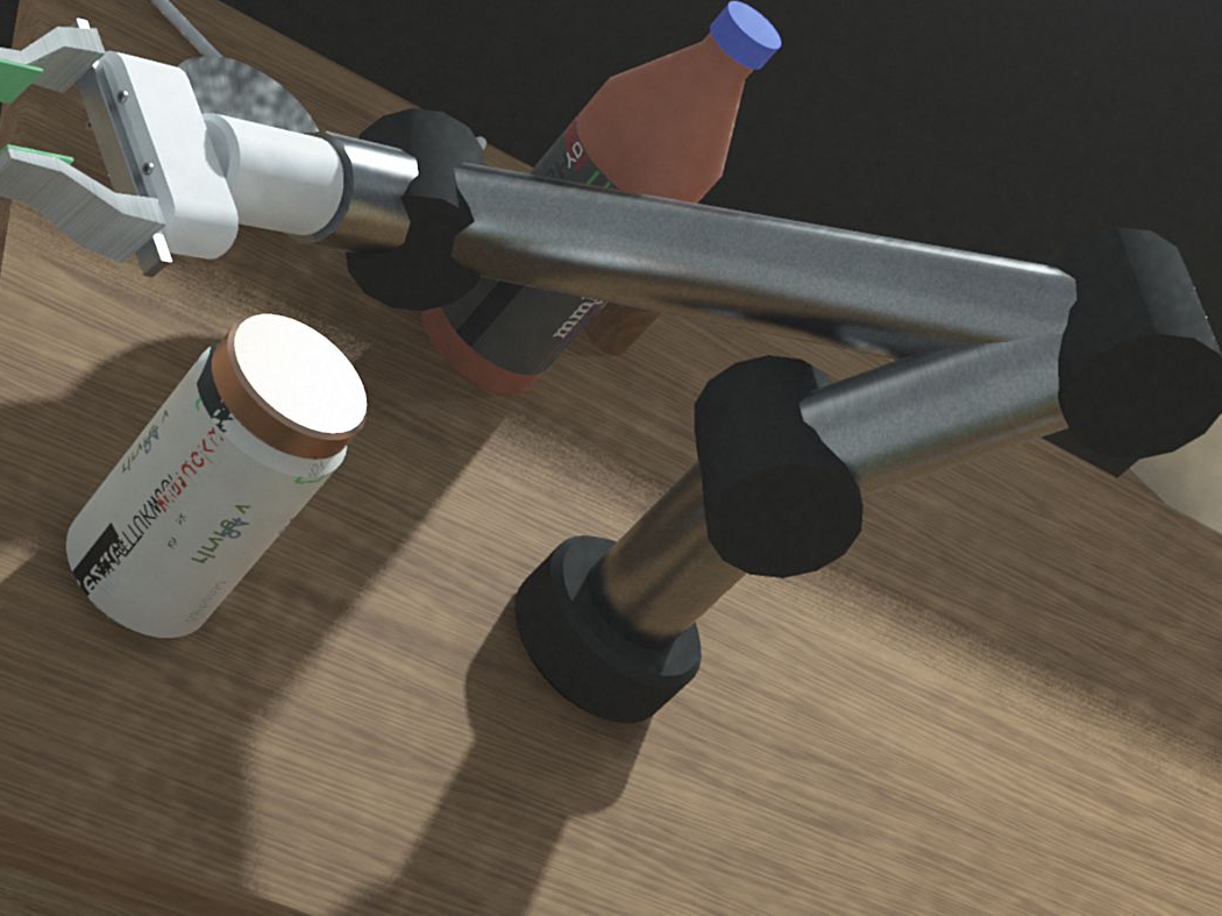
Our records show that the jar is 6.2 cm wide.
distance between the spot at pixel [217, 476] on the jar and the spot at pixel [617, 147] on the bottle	31.8 cm
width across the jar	6.2 cm
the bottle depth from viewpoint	104 cm
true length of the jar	13.4 cm
